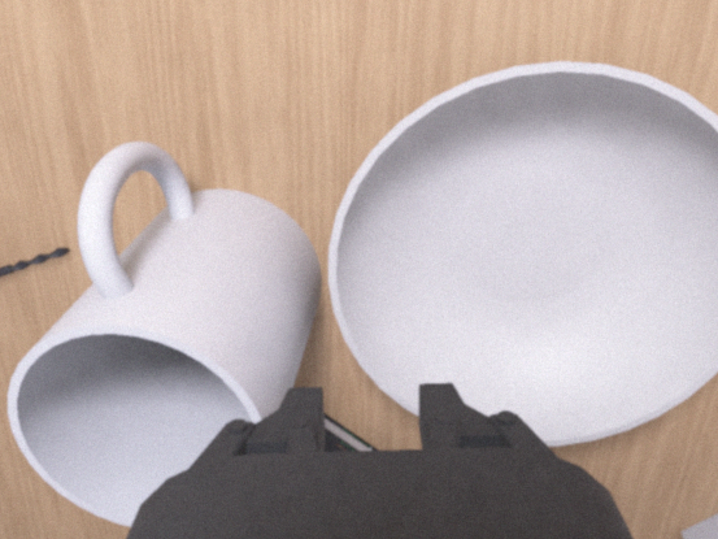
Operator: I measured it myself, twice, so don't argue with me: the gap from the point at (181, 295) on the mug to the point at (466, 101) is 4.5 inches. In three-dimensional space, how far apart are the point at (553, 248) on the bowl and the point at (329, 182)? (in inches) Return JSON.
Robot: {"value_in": 3.8}
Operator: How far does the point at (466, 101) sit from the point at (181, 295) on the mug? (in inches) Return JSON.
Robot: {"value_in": 4.5}
